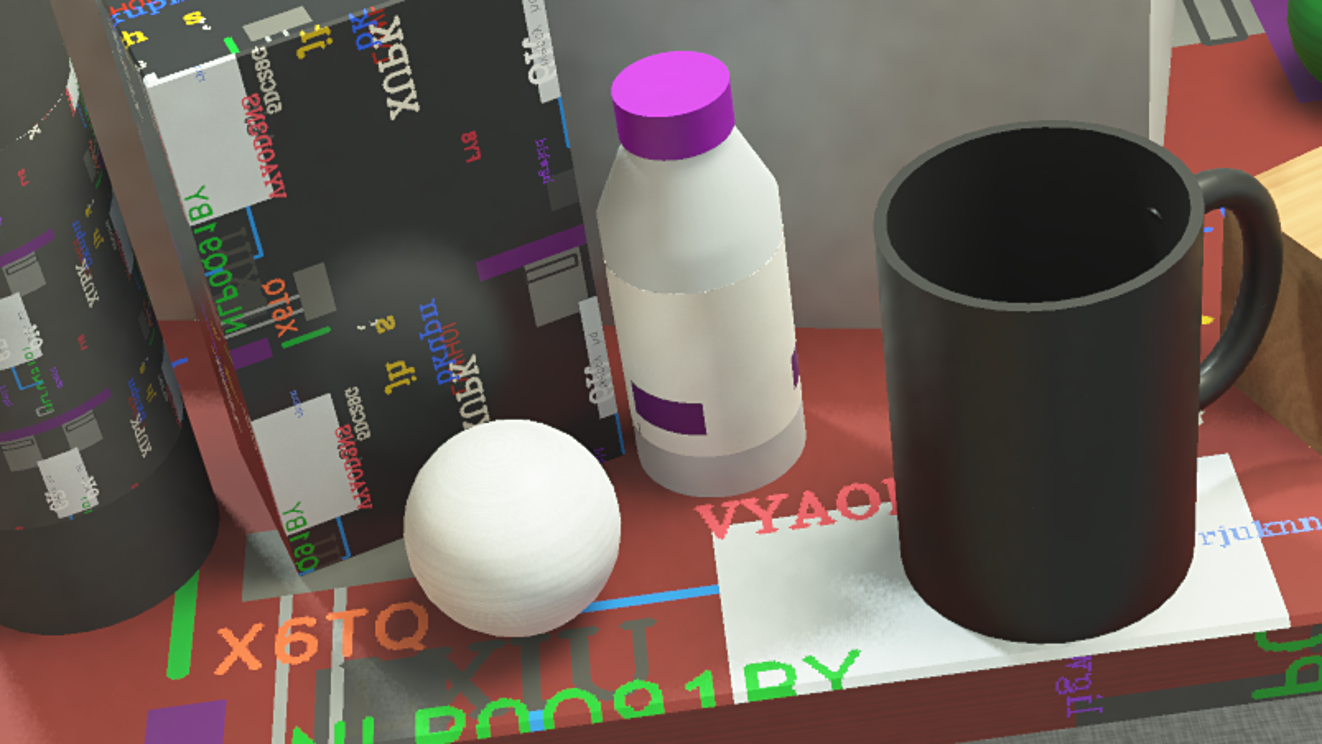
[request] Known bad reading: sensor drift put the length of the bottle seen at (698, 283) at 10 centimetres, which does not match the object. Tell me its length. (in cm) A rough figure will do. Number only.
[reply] 12
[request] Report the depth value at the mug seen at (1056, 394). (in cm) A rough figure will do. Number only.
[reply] 57
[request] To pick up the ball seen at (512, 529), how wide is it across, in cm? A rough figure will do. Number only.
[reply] 6
